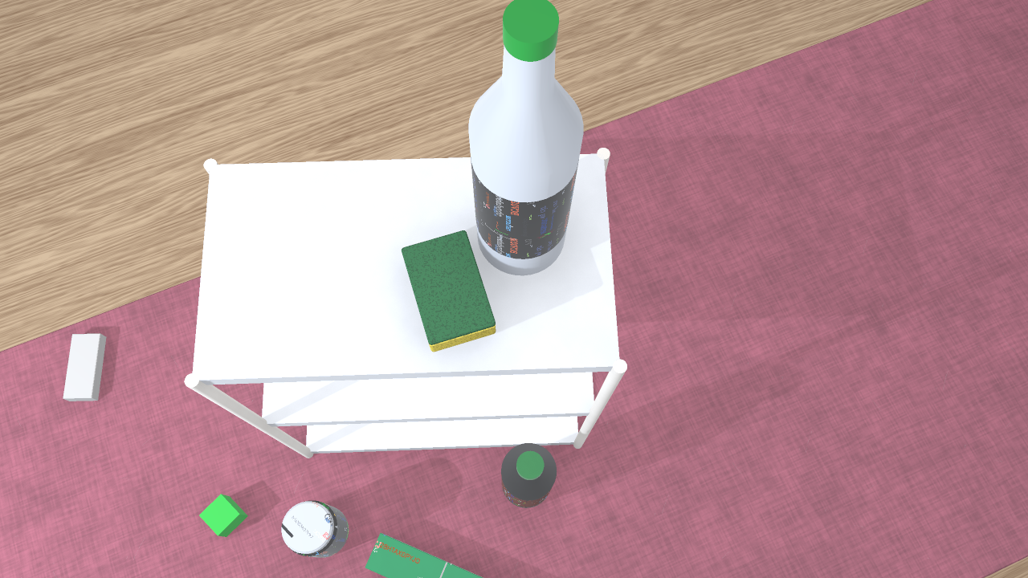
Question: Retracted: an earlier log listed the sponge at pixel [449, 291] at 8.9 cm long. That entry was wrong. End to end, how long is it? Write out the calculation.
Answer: Distance from the camera ≈ 69.6 cm
Edges: (433, 238), (464, 342)
Size in the image = sqrt((464 - 433)^2 + (342 - 238)^2) = 109 px
Focal length ≈ 850 px
Actual size = distance from the camera * size in the image / focal length = 69.6 * 109 / 850 = 8.9 cm
